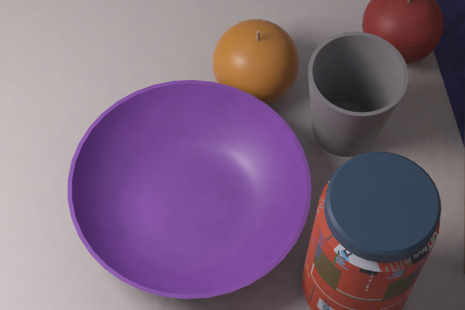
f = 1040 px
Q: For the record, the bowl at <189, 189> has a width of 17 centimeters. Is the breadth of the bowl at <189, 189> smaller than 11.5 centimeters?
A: No.
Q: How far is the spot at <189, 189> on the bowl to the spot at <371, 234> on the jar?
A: 19.7 centimeters.
